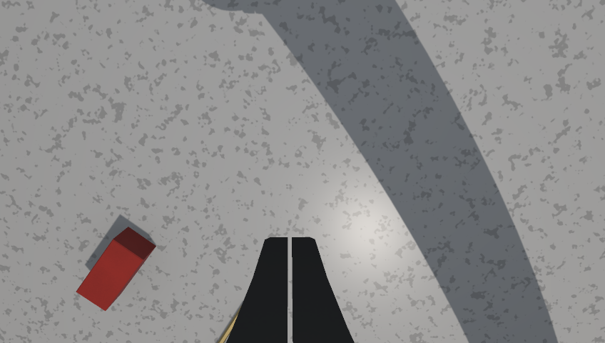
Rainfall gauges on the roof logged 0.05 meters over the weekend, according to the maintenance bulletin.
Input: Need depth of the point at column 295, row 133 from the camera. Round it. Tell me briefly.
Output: The depth of the point at column 295, row 133 is 0.28 meters.
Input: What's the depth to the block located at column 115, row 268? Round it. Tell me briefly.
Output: The depth of the block located at column 115, row 268 is 0.29 meters.
